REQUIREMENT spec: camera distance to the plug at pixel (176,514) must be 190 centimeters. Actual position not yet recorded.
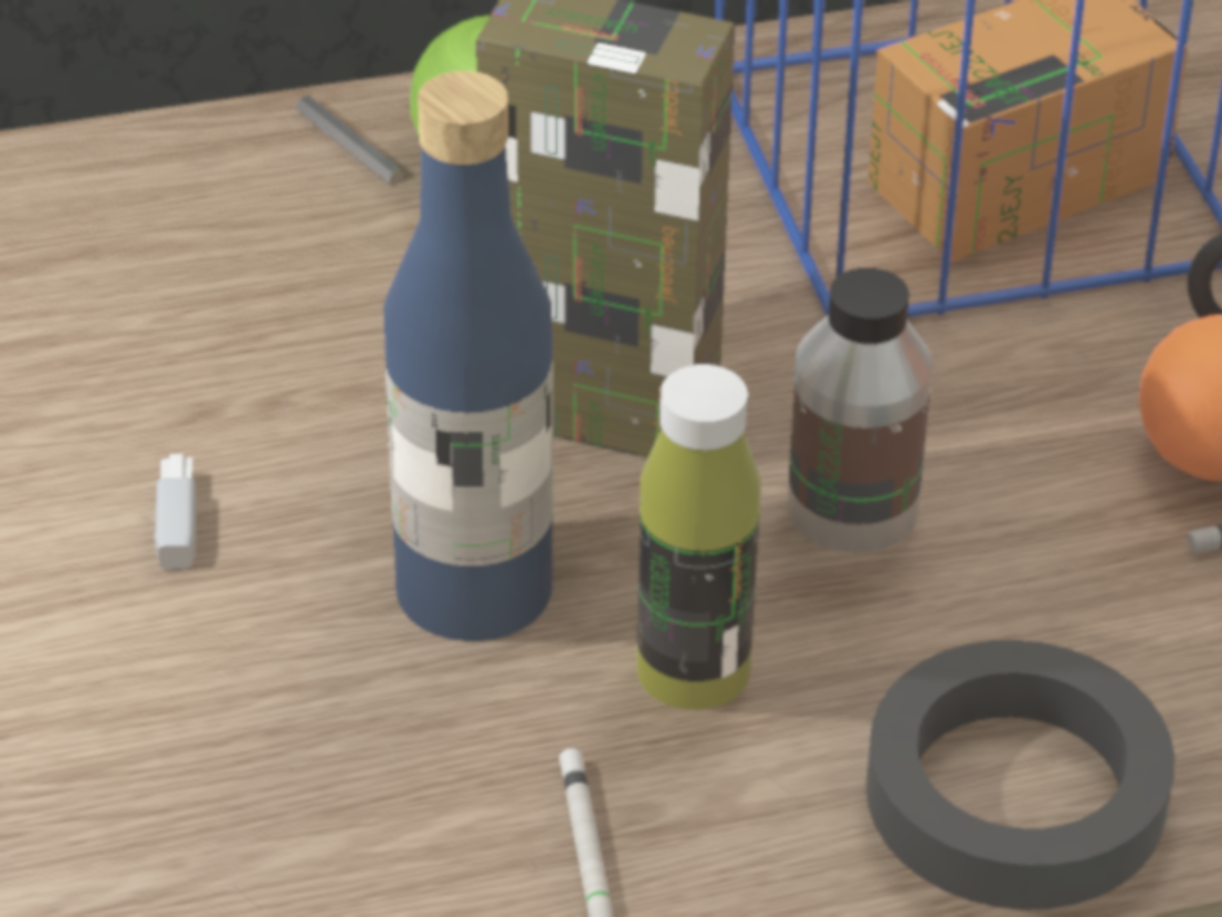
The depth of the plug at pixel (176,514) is 131 centimeters.
